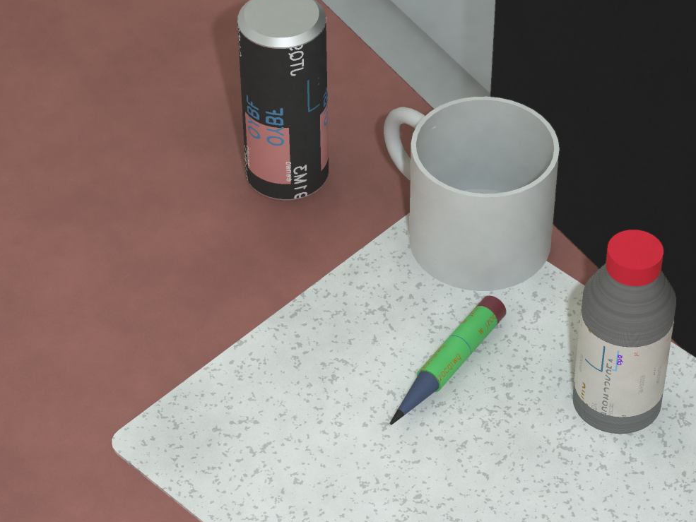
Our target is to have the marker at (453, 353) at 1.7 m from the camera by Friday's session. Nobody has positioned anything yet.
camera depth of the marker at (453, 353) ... 1.29 m
